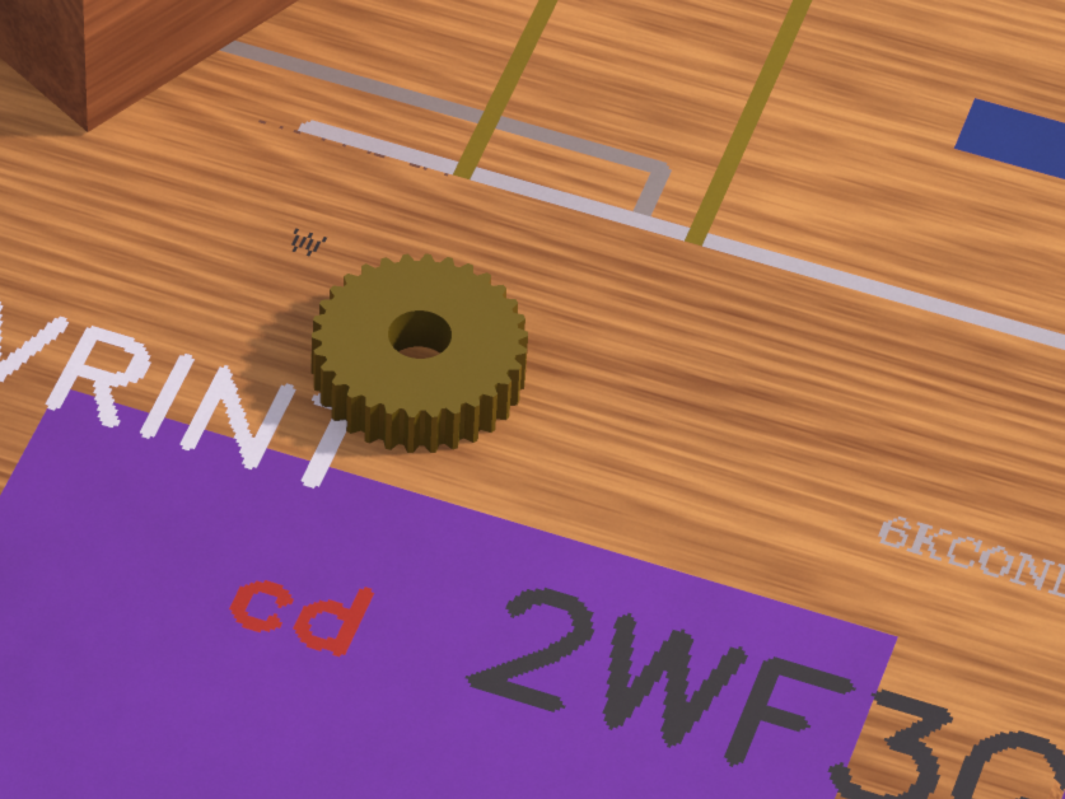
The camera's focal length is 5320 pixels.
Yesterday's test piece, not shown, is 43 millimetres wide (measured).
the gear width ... 37 millimetres
